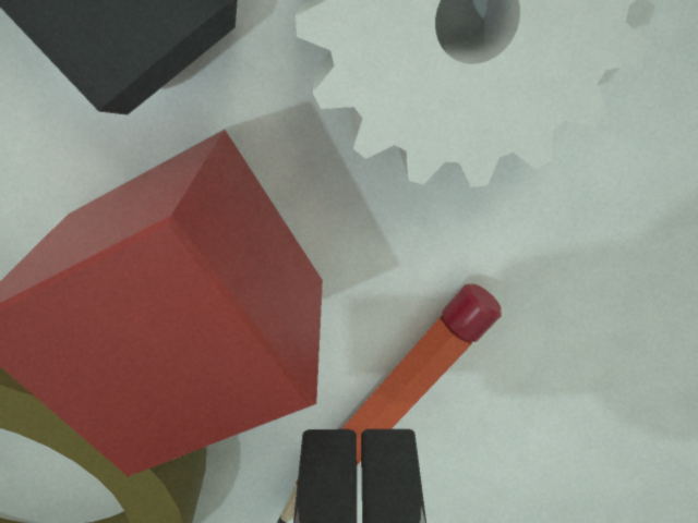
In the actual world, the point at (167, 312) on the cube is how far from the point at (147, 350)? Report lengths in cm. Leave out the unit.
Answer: 0.8
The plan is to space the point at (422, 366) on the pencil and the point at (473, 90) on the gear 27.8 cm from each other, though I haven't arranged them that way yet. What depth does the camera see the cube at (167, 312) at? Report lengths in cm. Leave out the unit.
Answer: 7.5
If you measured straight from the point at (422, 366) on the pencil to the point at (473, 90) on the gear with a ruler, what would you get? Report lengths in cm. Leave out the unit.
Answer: 6.5
